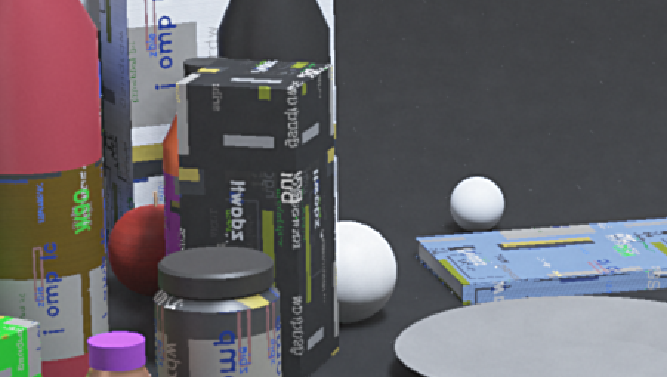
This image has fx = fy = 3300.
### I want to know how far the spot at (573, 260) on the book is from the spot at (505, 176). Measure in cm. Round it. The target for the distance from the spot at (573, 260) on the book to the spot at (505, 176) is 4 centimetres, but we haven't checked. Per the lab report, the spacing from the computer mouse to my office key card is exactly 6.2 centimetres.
That's roughly 31 centimetres.

